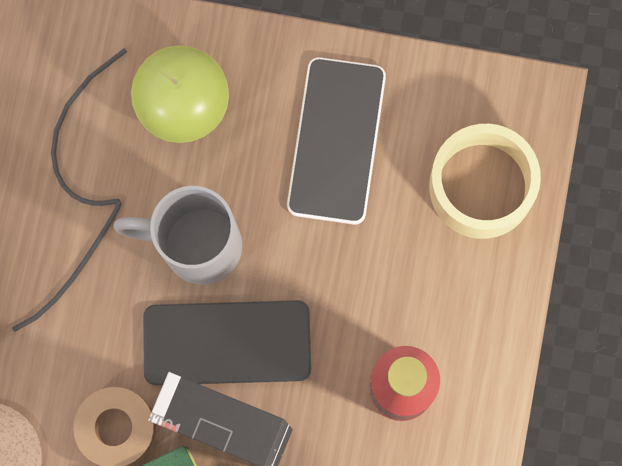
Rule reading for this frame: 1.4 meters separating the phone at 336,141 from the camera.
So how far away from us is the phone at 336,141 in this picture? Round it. 1.4 meters.
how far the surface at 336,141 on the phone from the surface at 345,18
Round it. 0.9 meters.
